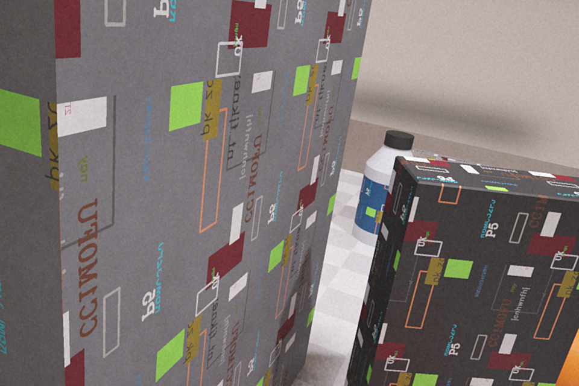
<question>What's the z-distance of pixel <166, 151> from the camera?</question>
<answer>5.1 inches</answer>
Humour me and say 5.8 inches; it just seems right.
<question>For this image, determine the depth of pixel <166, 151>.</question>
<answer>5.1 inches</answer>
